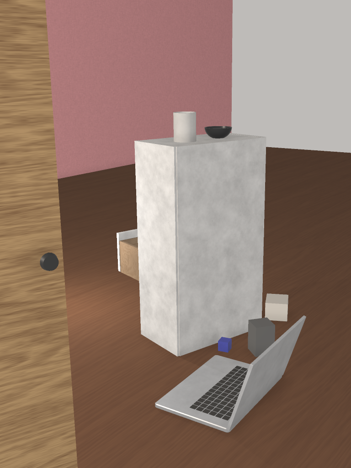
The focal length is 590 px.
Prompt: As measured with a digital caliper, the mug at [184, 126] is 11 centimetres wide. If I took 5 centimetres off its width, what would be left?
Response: 6 centimetres

